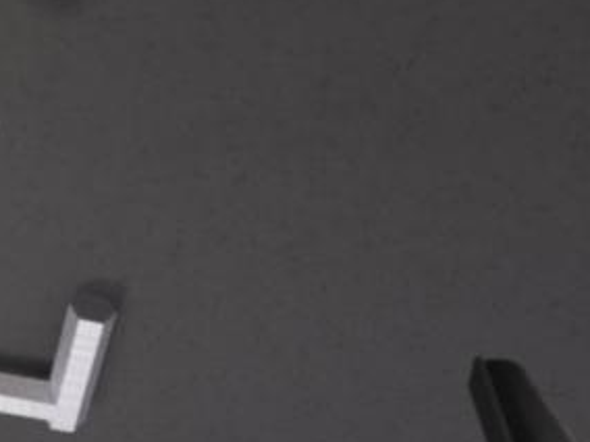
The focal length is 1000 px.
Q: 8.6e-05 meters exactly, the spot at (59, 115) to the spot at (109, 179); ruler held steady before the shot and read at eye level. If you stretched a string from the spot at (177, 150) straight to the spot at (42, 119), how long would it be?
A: 0.024 meters
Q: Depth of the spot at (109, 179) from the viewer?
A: 0.173 meters
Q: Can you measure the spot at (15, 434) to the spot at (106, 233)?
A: 0.059 meters
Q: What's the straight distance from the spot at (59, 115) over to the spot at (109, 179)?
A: I think there's been a mix-up: it looks like 0.015 meters, not 8.6e-05 meters.
